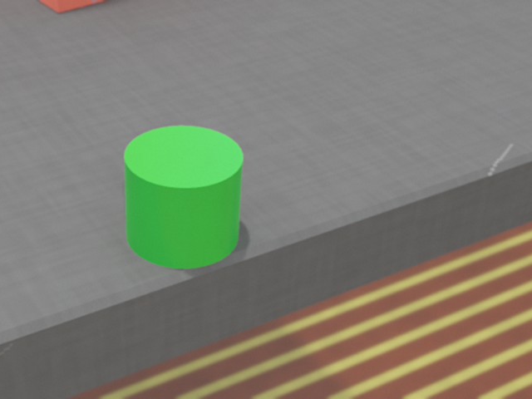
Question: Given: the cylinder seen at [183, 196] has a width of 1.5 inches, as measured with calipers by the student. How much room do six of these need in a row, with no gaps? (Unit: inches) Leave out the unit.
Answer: 9

